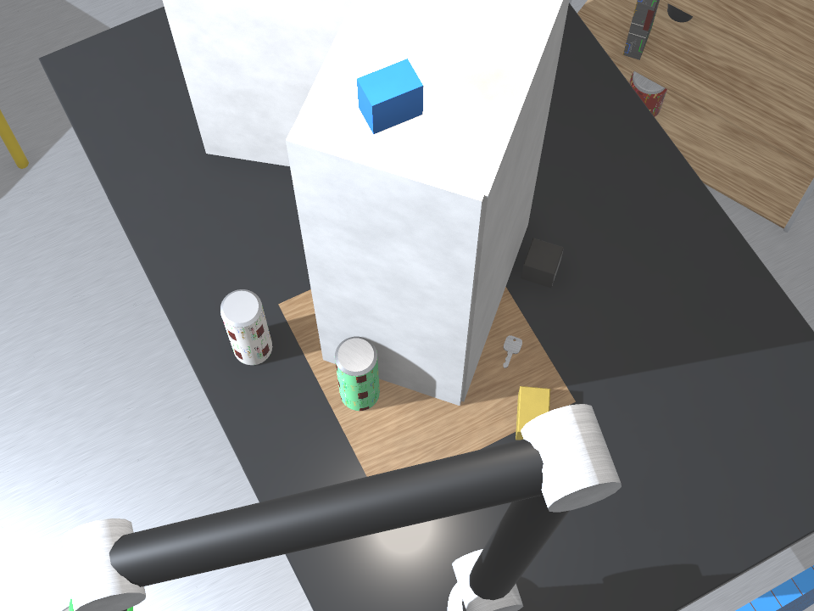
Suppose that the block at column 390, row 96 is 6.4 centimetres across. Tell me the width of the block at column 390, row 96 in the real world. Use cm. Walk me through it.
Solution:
Physical size ~ 6.4 cm (your figure)
There's nothing to calculate: the width is 6.4 cm.
